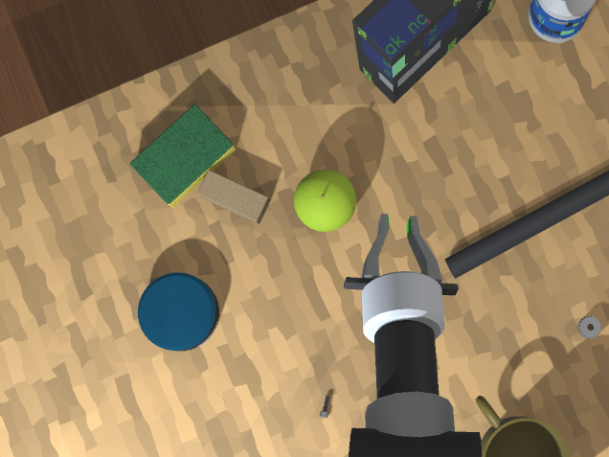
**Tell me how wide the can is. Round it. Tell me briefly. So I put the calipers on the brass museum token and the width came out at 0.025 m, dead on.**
The width of the can is 0.09 m.

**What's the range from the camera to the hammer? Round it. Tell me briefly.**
The hammer is at a depth of 1.32 m.

